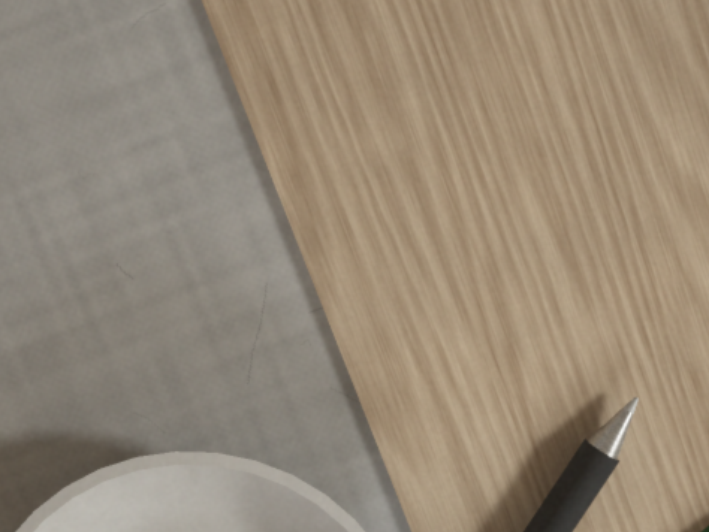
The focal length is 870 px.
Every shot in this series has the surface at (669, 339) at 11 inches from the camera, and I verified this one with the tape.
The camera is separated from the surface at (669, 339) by 11 inches.
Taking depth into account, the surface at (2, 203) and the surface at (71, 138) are 1.2 inches apart.
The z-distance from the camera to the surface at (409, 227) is 10.7 inches.
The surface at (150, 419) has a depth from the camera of 11 inches.
